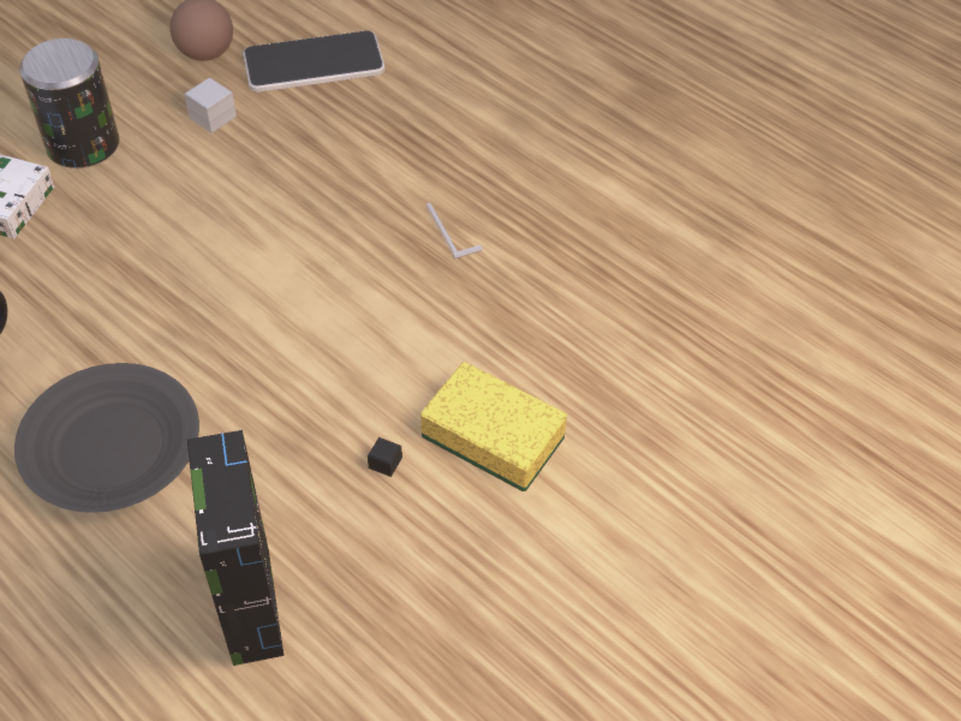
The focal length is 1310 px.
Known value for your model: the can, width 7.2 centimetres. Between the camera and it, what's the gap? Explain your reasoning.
Physical size = 7.2 cm (from the question)
Edges: (33, 115), (106, 91)
Size in the image = sqrt((106 - 33)^2 + (115 - 91)^2) = 77 px
Distance from the camera = focal length * physical size / size in the image = 1310 * 7.2 / 77 = 122.5 cm
